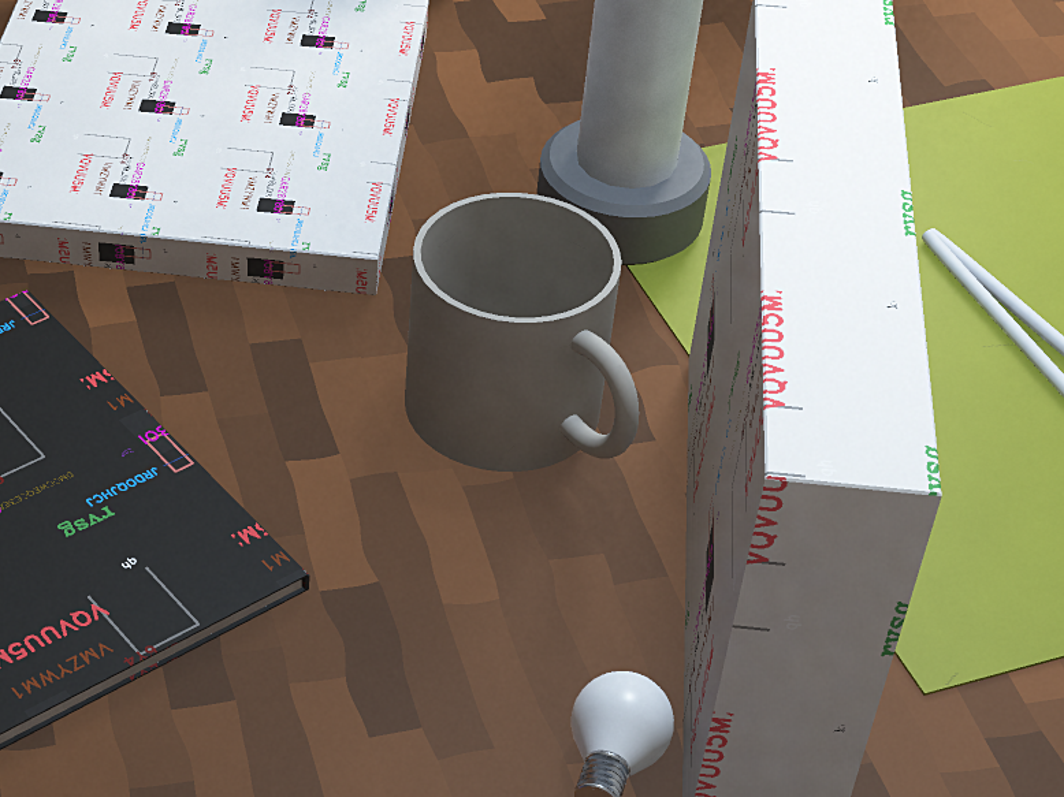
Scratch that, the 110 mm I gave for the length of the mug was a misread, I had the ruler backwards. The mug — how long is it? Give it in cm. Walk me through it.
Distance ≈ 94.5 cm
Opposite edges: (521, 193), (521, 470)
Span in the image = 470 − 193 = 277 px
Focal length ≈ 2220 px
Actual span = distance × span in the image ÷ focal length = 94.5 × 277 ÷ 2220 = 11.8 cm
